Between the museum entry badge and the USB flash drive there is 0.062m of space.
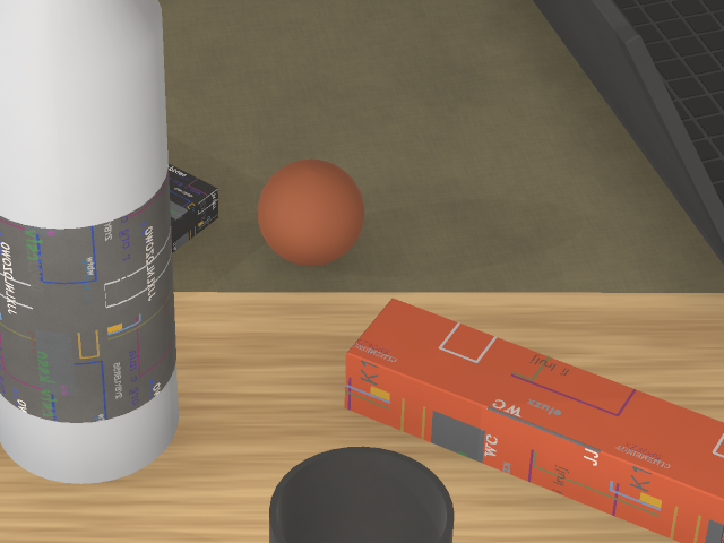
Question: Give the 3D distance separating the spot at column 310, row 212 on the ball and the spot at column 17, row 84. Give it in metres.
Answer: roughly 0.26m

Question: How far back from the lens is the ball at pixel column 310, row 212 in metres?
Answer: roughly 1.12m

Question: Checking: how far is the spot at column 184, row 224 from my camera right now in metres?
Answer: roughly 1.16m

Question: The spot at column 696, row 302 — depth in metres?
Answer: roughly 1.14m

